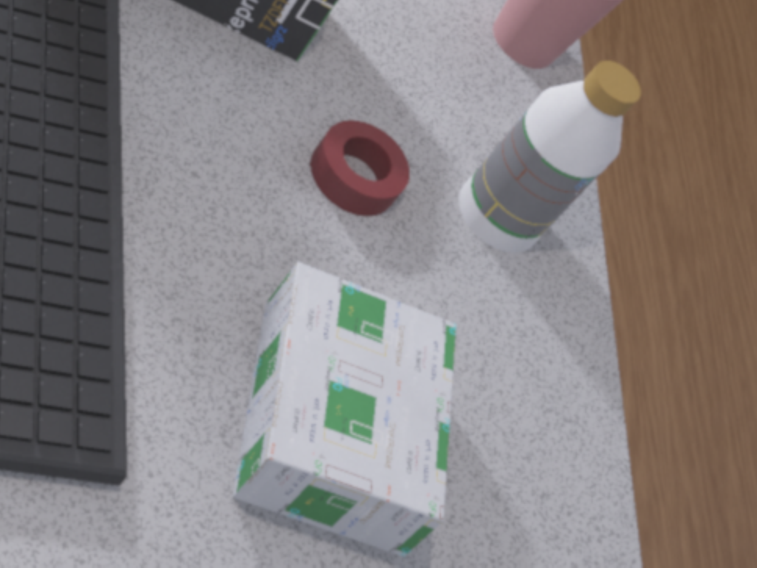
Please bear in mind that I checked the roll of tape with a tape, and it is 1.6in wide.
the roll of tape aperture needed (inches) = 1.6
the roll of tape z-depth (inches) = 26.9
